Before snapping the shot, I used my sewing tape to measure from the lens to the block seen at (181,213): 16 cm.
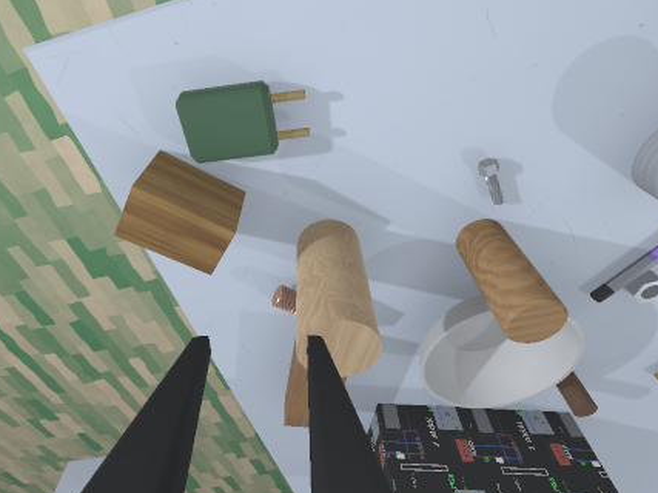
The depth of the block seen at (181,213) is 16 cm.
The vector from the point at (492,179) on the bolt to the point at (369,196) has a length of 6 cm.
